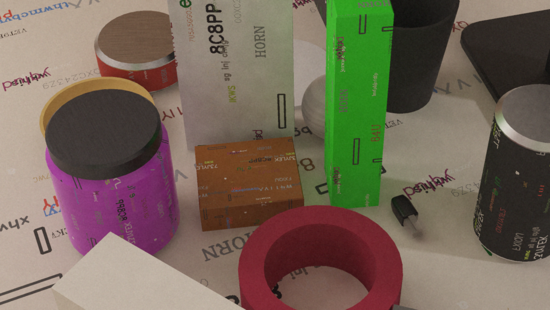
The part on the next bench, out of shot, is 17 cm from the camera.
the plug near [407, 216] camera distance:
68.3 cm.
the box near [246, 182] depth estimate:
69.2 cm.
